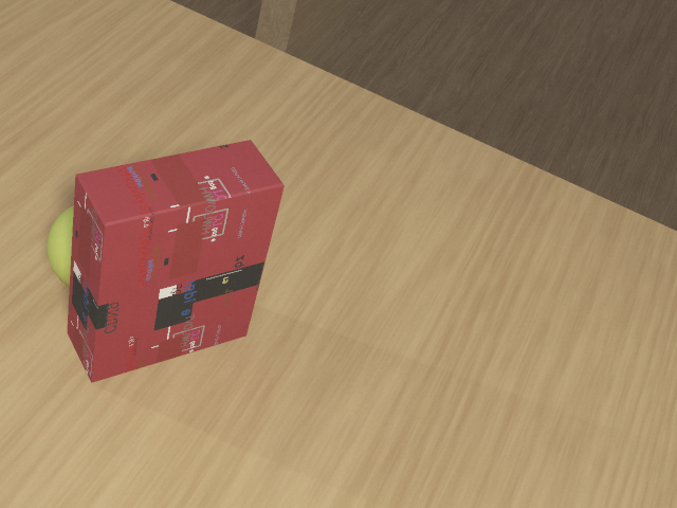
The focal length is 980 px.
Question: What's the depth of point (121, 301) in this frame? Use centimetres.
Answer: Approx. 36.4 cm

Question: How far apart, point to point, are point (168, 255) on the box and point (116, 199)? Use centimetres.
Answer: Approx. 3.2 cm

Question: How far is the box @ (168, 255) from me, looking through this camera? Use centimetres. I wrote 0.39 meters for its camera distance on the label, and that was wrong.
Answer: Approx. 36 cm

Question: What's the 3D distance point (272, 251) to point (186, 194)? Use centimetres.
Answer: Approx. 12.3 cm

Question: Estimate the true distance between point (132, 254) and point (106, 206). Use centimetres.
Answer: Approx. 2.2 cm

